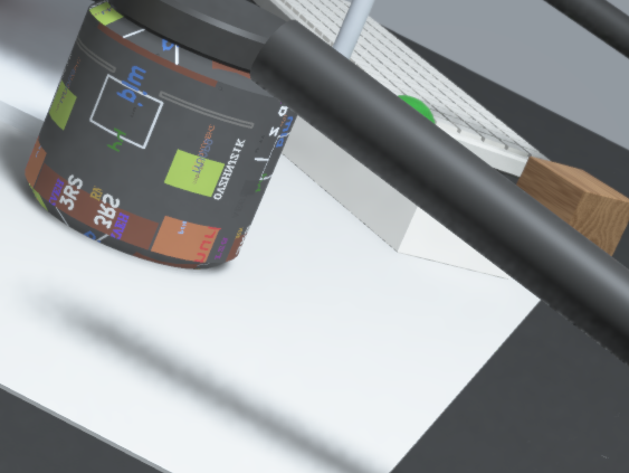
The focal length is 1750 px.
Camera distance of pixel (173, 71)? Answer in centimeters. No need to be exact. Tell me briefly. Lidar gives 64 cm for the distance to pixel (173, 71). 64 cm.
